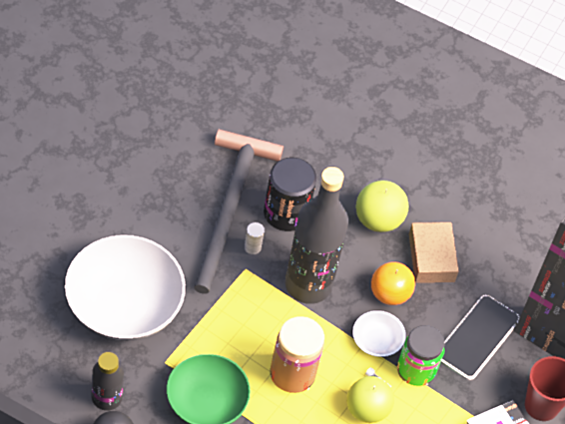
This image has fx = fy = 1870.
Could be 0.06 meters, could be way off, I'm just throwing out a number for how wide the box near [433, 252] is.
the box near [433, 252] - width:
0.07 meters
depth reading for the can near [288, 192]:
2.93 meters
